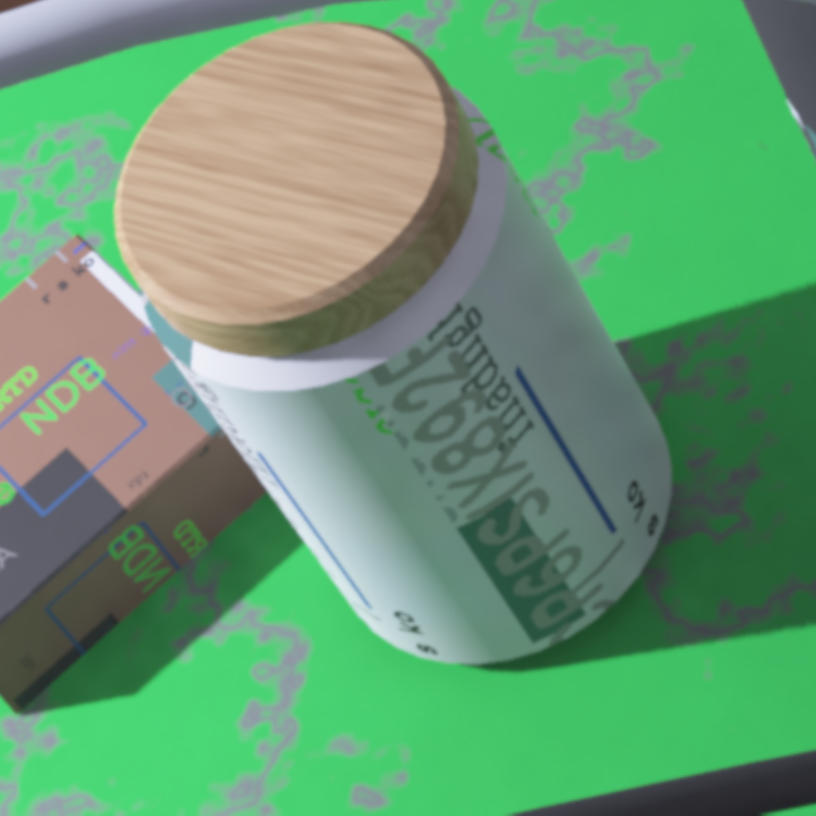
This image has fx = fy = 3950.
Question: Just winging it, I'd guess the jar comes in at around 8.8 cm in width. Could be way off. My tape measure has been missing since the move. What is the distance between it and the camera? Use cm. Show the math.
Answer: Actual size ≈ 7.3 cm
Opposite edges: (237, 447), (554, 243)
Size in the image = sqrt((554 - 237)^2 + (447 - 243)^2) = 377 px
Distance from the camera = focal length * actual size / size in the image = 3950 * 7.3 / 377 = 76.5 cm
